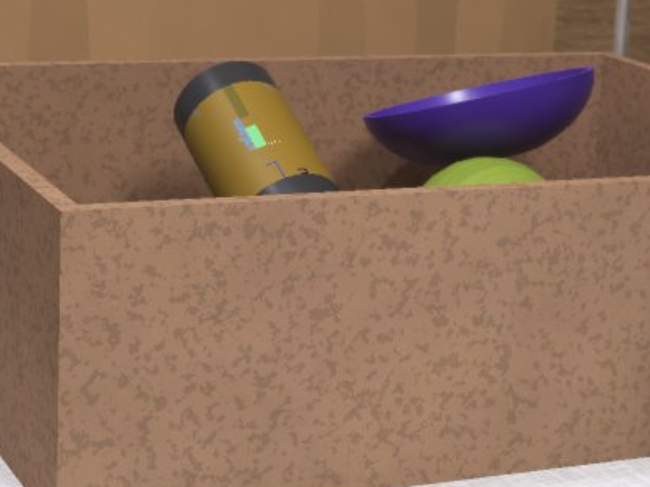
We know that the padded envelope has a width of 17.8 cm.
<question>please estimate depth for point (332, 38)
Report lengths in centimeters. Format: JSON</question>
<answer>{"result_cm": 134.6}</answer>
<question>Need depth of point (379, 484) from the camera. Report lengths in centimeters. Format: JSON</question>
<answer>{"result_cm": 81.1}</answer>
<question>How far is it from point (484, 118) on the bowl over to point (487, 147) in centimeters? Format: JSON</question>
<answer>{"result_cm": 2.1}</answer>
